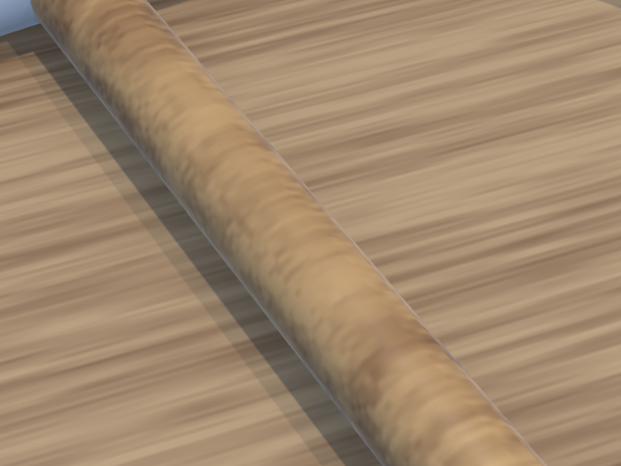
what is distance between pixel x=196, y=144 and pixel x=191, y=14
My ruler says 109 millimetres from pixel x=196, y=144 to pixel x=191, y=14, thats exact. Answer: 109 millimetres
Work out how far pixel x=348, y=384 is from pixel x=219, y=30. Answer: 188 millimetres
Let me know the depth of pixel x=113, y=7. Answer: 541 millimetres
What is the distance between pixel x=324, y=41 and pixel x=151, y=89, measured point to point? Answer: 87 millimetres
